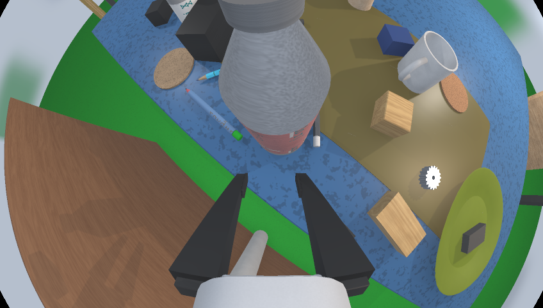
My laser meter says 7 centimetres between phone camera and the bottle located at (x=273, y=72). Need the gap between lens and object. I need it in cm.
7 centimetres
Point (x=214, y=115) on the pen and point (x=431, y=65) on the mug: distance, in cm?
around 30 centimetres
